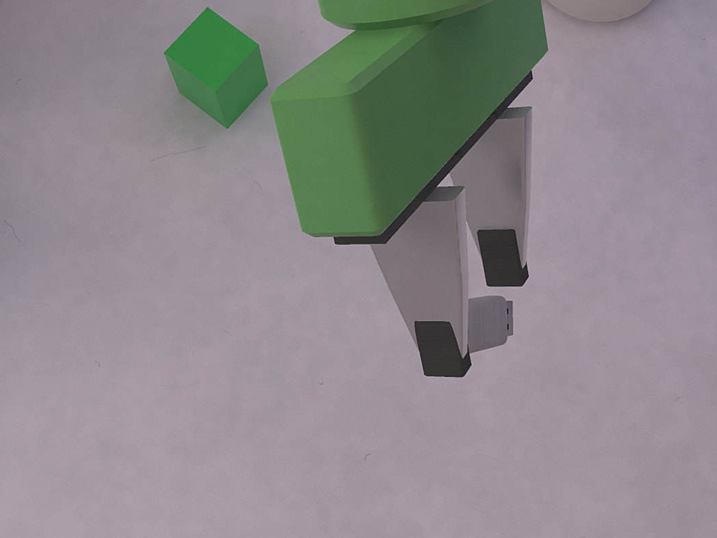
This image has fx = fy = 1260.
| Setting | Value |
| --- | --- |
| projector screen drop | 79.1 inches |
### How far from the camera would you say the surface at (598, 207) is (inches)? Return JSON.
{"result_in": 28.6}

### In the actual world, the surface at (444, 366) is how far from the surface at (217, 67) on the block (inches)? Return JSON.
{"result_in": 14.4}

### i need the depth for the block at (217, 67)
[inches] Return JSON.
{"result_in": 27.8}

